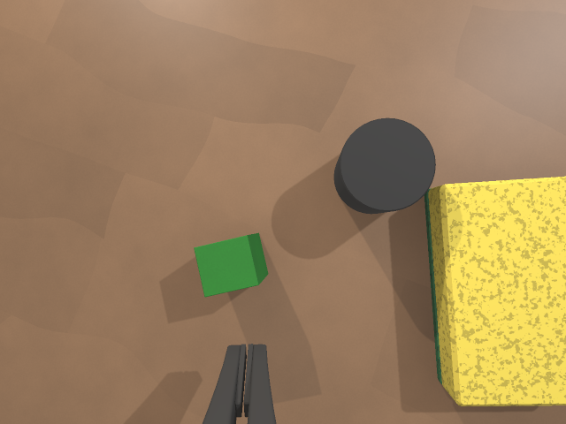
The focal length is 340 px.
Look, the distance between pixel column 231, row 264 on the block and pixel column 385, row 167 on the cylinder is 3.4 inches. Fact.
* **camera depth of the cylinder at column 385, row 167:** 6.1 inches
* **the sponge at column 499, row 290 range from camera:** 6.5 inches
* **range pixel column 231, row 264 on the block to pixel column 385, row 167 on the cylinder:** 3.4 inches
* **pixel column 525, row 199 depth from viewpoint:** 6.5 inches
